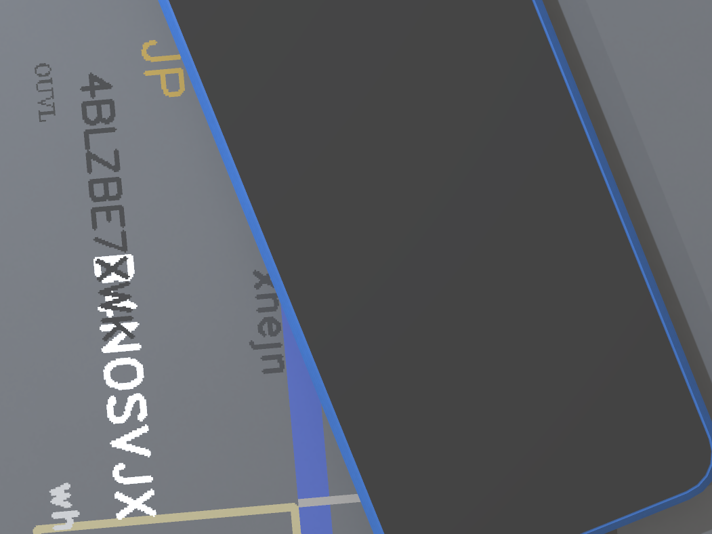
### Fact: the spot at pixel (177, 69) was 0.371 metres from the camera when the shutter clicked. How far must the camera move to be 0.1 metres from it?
0.271 metres

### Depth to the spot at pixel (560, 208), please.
0.363 metres

